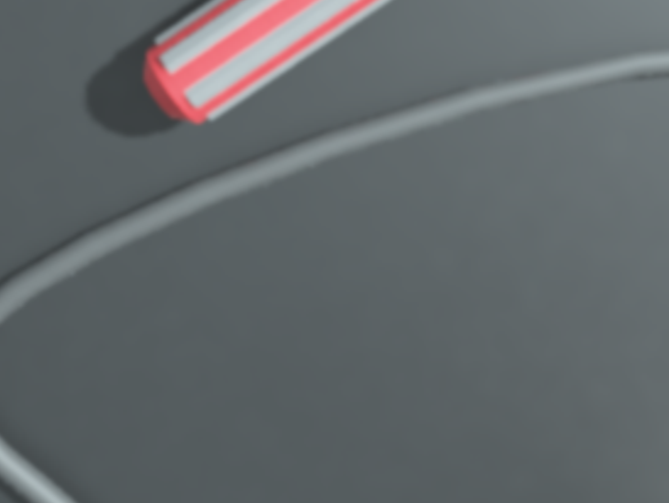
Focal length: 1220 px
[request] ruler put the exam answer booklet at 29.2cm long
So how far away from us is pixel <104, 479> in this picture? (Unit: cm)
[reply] 23.6
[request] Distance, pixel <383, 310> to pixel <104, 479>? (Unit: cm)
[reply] 6.1
